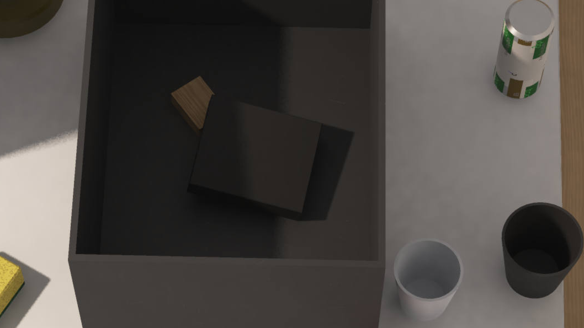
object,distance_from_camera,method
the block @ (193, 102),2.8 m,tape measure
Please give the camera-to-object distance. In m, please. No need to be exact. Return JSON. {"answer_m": 2.8}
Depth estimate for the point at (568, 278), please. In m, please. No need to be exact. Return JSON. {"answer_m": 4}
